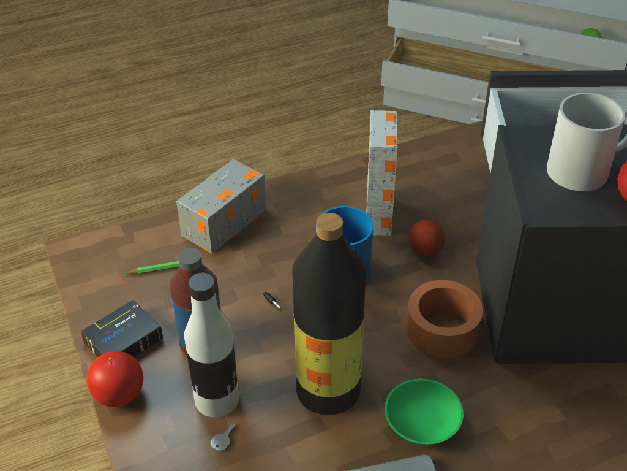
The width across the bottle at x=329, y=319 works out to 8.5 cm.
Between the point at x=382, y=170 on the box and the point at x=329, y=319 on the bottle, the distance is 35.8 cm.
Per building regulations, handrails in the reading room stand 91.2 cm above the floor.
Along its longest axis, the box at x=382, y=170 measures 19.9 cm.
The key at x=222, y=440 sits 118.7 cm from the camera.
